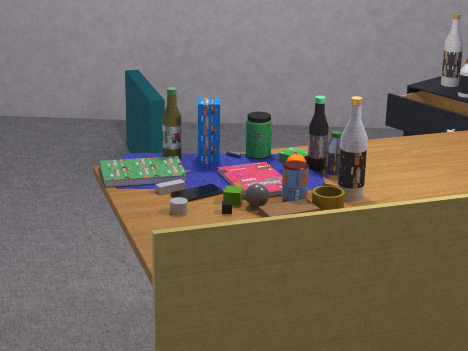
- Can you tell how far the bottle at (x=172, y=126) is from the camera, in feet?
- Roughly 10 feet.
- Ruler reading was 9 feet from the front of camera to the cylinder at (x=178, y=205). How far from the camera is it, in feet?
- 9 feet from the camera.
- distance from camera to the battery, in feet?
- It's 10 feet away.
